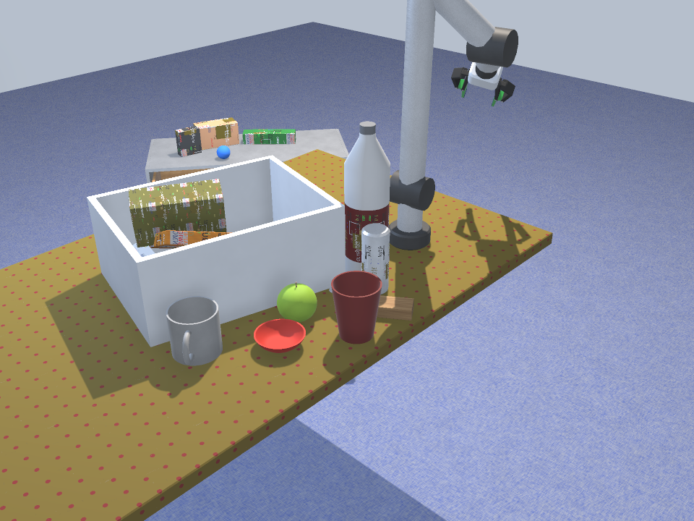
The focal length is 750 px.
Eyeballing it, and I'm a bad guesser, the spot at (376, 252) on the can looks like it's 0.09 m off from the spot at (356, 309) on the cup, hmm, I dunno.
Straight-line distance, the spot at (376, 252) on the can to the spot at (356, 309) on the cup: 0.17 m.
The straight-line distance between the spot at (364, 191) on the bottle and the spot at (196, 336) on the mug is 0.41 m.
